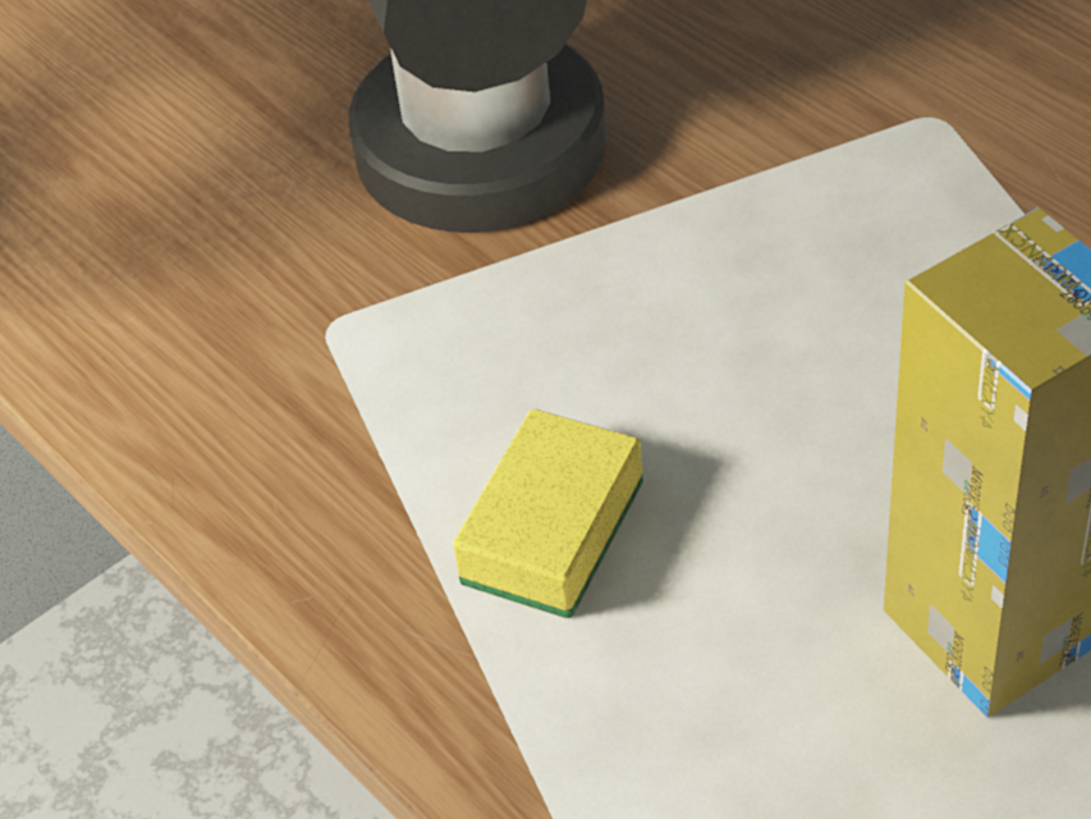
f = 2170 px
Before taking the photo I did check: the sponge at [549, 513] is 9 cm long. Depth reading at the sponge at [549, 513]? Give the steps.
Actual span ≈ 9.0 cm (as stated)
Opposite edges: (503, 598), (593, 425)
Span in pixels = √((593 − 503)² + (598 − 425)²) = 195 px
Distance from the camera = focal length × actual span / span in pixels = 2170 × 9.0 / 195 = 100.2 cm
